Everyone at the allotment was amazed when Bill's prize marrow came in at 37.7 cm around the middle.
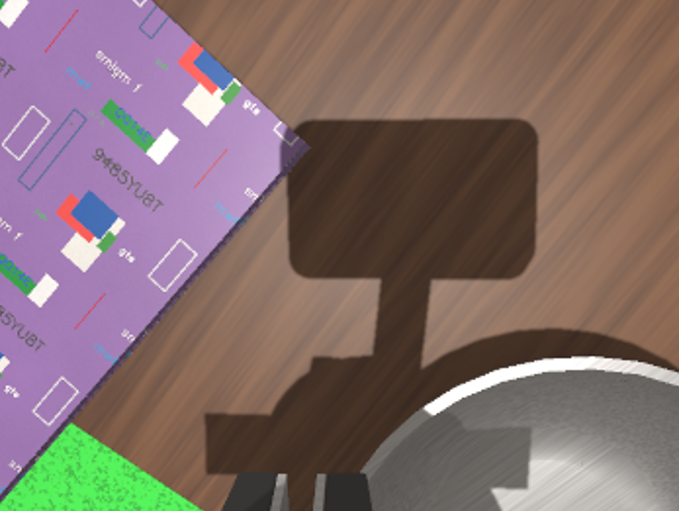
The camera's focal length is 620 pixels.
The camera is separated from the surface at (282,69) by 18.6 cm.
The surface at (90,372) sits 18.5 cm from the camera.
